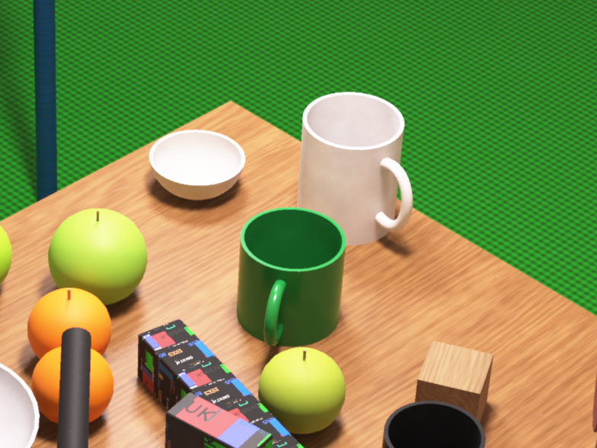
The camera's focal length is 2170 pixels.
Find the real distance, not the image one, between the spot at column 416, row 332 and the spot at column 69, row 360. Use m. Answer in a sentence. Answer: The direct distance between the spot at column 416, row 332 and the spot at column 69, row 360 works out to 0.35 m.
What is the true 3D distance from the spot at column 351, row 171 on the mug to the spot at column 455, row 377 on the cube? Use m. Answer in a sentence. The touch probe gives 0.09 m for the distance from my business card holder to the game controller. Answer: The Euclidean distance from the spot at column 351, row 171 on the mug to the spot at column 455, row 377 on the cube measures 0.24 m.
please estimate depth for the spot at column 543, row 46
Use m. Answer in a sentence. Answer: The depth at the spot at column 543, row 46 is 3.34 m.
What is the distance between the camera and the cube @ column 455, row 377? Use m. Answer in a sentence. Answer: The cube @ column 455, row 377 has a depth from the camera of 1.68 m.
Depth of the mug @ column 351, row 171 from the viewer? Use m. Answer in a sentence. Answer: In camera coordinates, the mug @ column 351, row 171 has a depth of 1.84 m.
